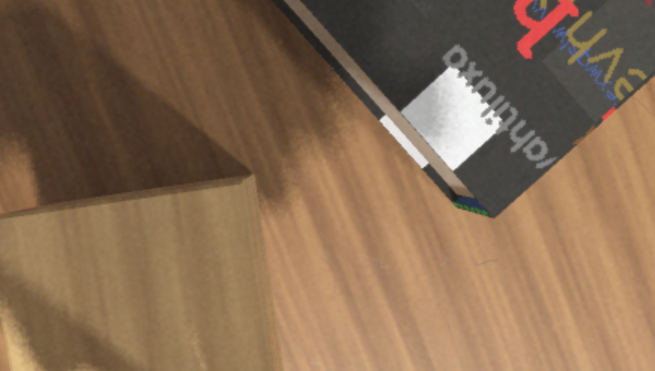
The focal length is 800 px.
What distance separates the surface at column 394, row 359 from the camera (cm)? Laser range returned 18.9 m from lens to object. I think there's been a mix-up: it looks like 18.9 cm, not 18.9 m.
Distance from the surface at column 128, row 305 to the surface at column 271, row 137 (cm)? 6.1 cm
